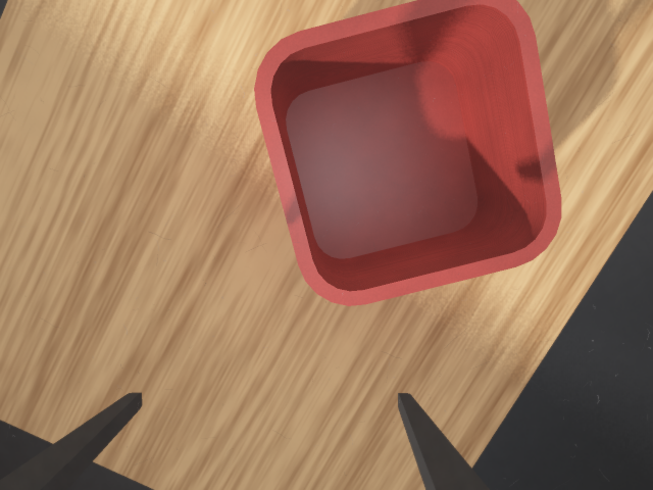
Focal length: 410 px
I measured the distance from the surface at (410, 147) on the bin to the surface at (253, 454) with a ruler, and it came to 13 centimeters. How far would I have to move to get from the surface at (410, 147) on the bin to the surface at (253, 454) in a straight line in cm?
13 centimeters

